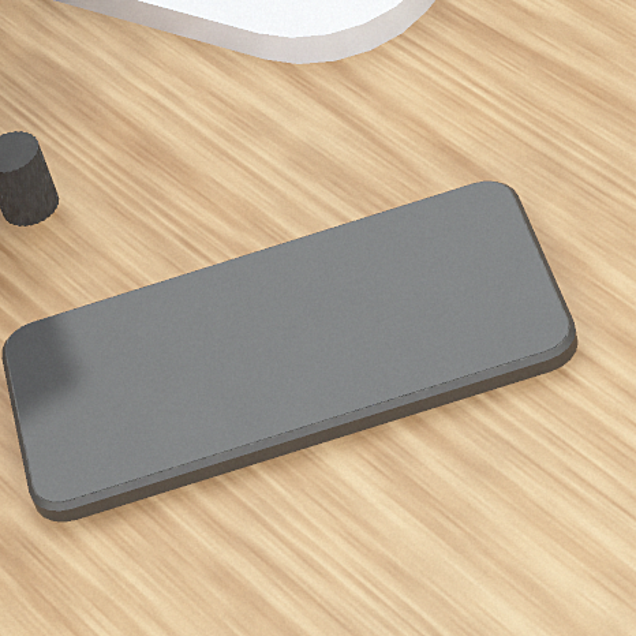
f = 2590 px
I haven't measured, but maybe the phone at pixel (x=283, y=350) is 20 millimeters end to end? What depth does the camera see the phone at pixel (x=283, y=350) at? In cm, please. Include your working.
Physical span ≈ 16.1 cm
Endpoints: (16, 432), (549, 265)
Span in the image = √((549 - 16)² + (432 - 265)²) = 559 px
Depth = focal length · physical span / span in the image = 2590 · 16.1 / 559 = 74.6 cm
